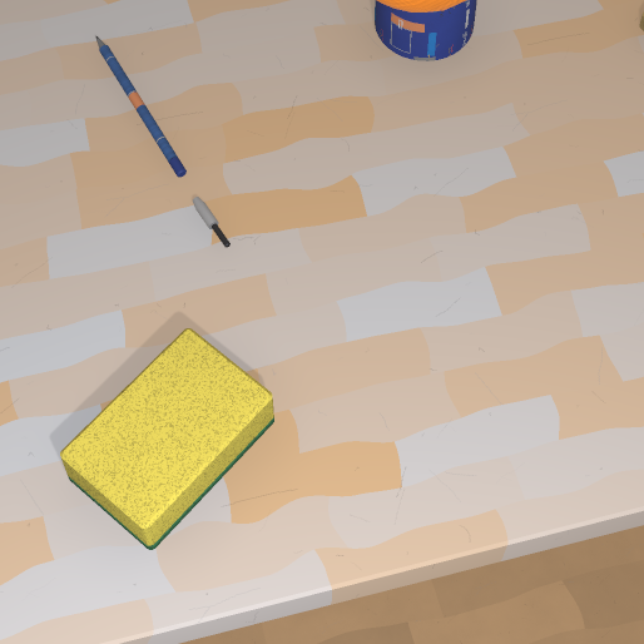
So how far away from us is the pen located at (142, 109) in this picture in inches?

40.5

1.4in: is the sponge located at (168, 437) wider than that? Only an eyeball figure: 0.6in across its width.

yep

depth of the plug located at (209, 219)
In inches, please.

38.7

